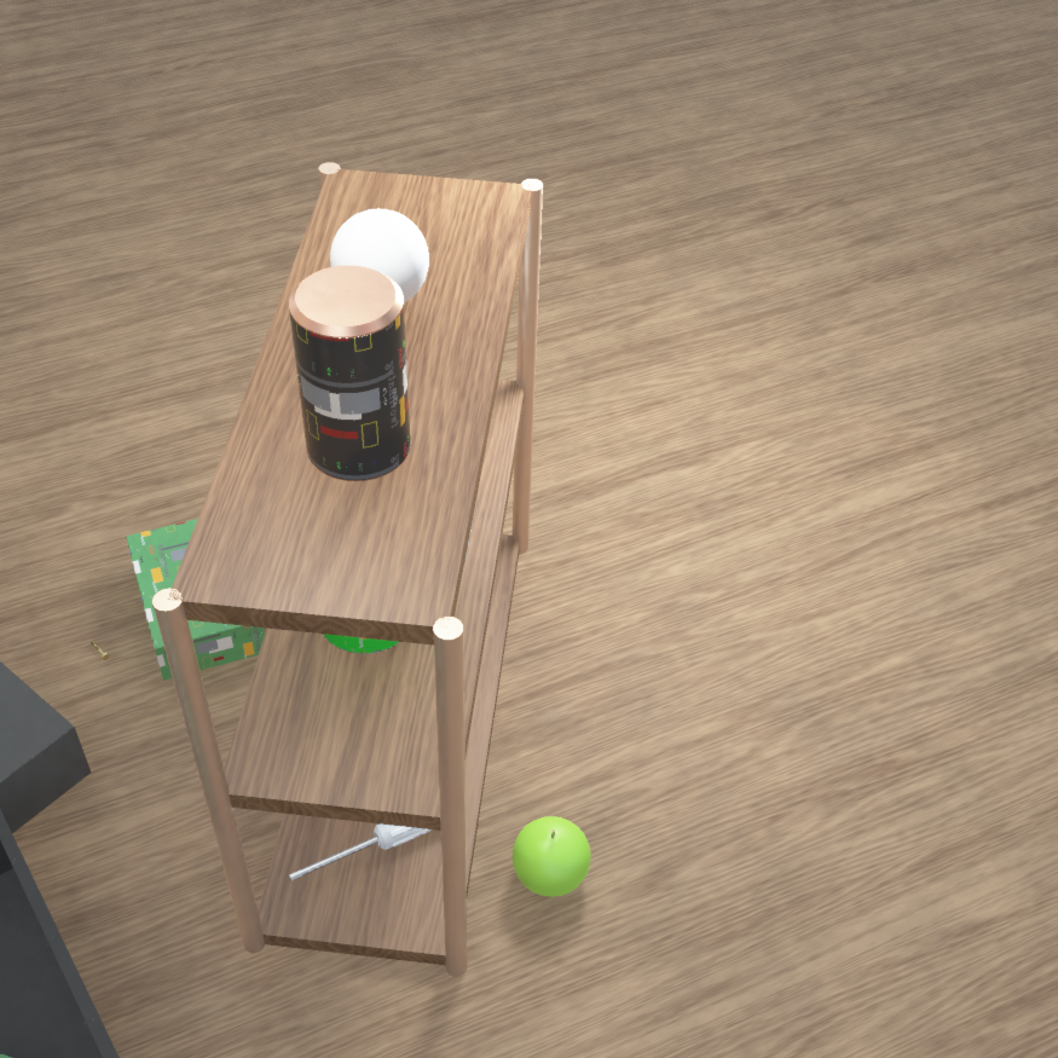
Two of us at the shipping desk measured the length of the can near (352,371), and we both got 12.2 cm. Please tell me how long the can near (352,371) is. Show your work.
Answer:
Actual size = 12.2 cm (as stated)
No estimate is needed, so the answer is 12.2 cm.
